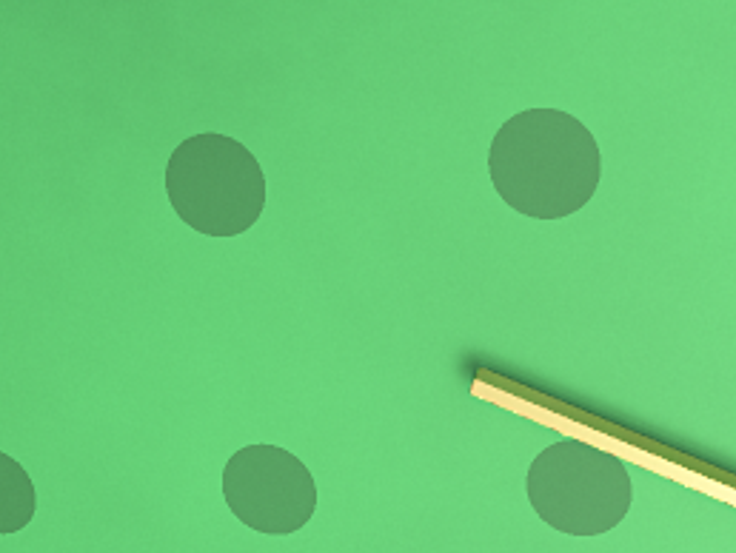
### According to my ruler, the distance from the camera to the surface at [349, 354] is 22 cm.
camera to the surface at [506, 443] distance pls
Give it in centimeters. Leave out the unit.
21.7

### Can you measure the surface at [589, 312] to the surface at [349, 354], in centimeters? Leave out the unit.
3.8

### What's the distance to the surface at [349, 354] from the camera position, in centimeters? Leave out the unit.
22

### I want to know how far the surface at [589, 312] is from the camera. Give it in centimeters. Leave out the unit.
20.6

